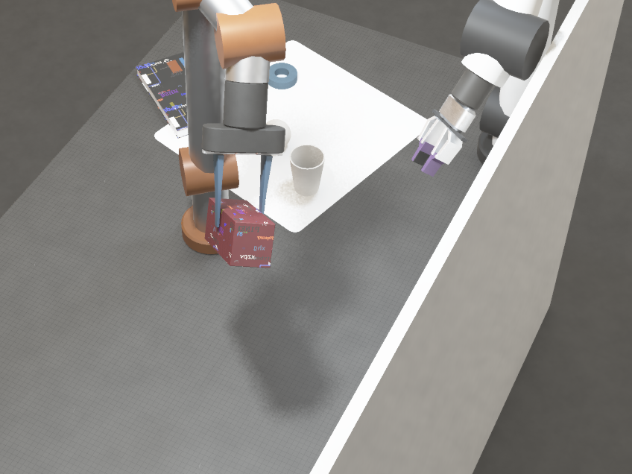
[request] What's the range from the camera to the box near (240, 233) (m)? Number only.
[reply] 2.01
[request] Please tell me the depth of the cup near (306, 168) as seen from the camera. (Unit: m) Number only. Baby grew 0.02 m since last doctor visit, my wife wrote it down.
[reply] 2.56
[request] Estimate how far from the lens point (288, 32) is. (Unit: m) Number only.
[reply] 2.98
